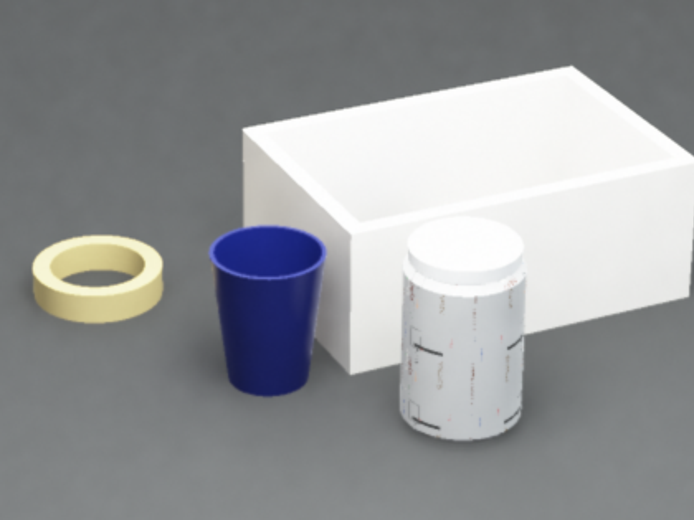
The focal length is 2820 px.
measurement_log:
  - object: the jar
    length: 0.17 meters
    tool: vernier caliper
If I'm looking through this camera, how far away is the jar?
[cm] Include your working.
Actual span ≈ 17.0 cm (from the question)
Opposite edges: (461, 441), (465, 219)
Span in the image = √((465 - 461)² + (441 - 219)²) = 222 px
Depth = focal length · actual span / span in the image = 2820 · 17.0 / 222 = 215.9 cm
